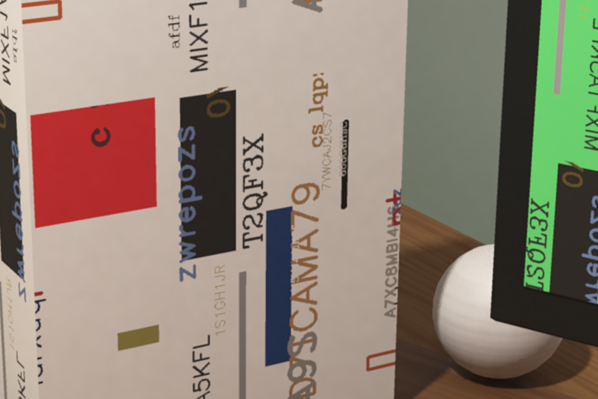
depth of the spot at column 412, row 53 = 130.9 cm
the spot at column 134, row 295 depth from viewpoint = 62 cm
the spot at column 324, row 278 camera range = 66.1 cm
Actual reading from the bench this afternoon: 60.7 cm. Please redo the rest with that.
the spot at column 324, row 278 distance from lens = 60.7 cm
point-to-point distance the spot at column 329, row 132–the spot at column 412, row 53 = 62.1 cm
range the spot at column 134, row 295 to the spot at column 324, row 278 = 7.4 cm
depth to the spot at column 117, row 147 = 55 cm
